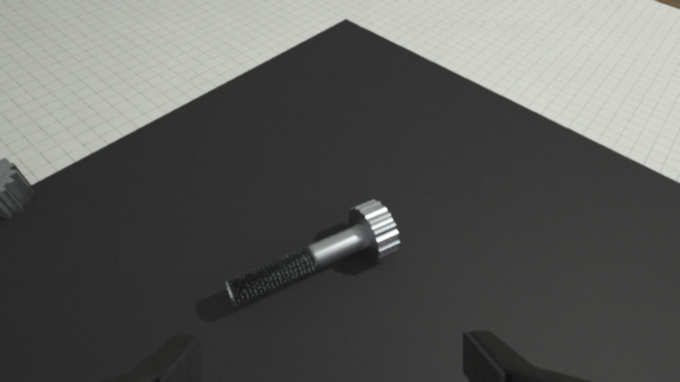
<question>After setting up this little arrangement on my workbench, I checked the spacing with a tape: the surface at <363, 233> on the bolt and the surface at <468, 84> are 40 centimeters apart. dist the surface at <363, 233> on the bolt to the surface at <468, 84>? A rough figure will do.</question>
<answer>40 centimeters.</answer>
